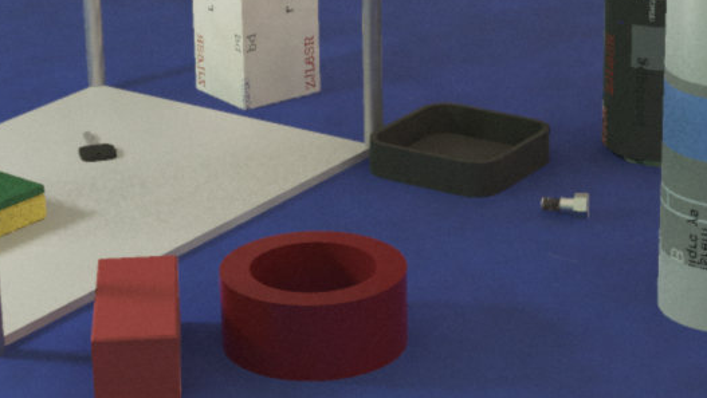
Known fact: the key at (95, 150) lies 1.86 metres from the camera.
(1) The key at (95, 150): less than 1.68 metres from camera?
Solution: No
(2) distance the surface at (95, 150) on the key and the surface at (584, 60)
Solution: 0.51 metres
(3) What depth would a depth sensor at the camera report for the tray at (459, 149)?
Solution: 1.87 metres
